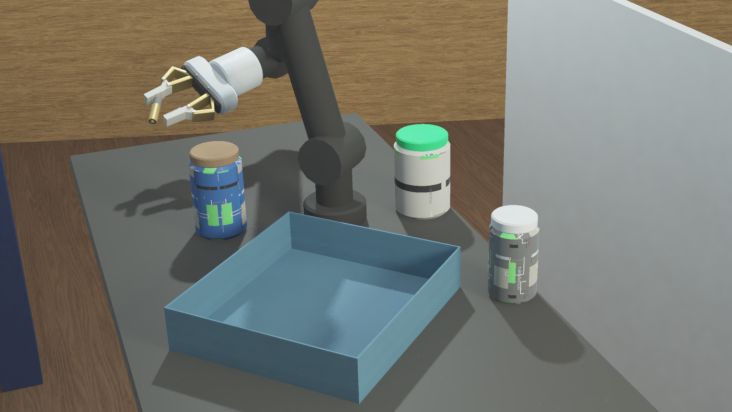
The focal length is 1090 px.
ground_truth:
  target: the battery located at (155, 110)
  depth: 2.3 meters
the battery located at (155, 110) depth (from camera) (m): 2.3
